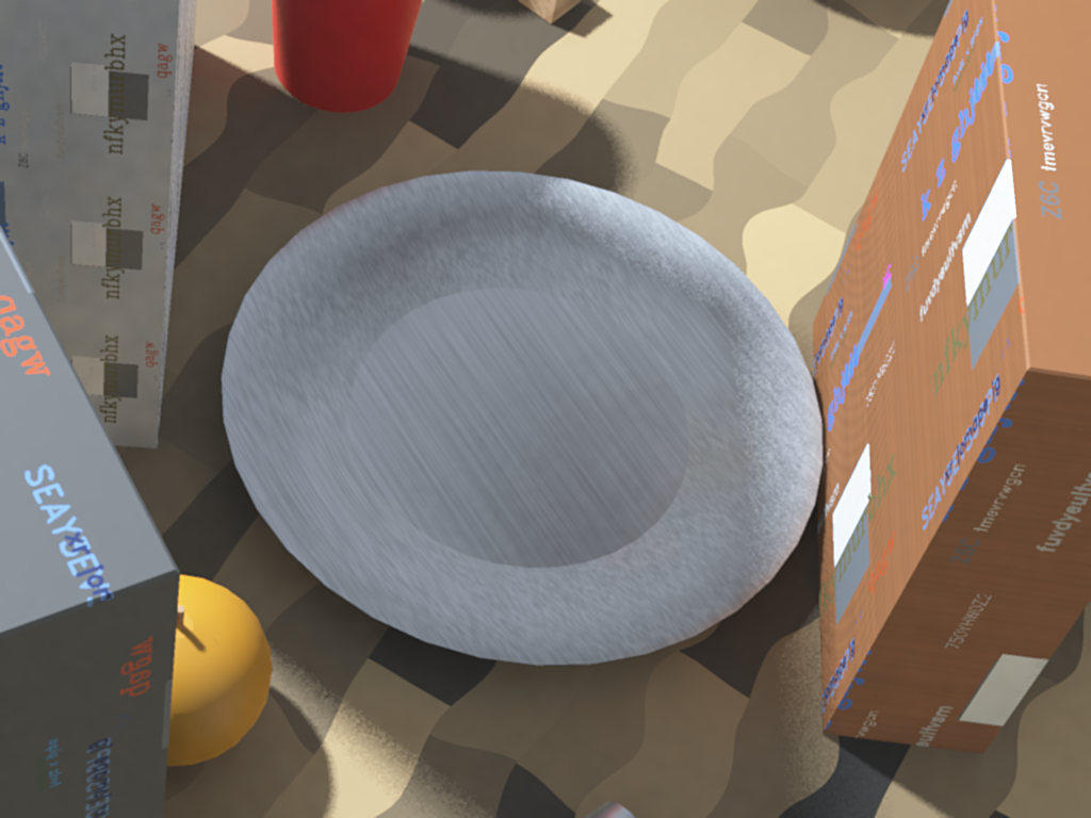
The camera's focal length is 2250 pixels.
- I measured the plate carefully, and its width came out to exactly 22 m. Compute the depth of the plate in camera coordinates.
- I'd estimate 82.2 centimeters.
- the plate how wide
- That 22 m doesn't fit this picture. I'd estimate 21.7 centimeters.
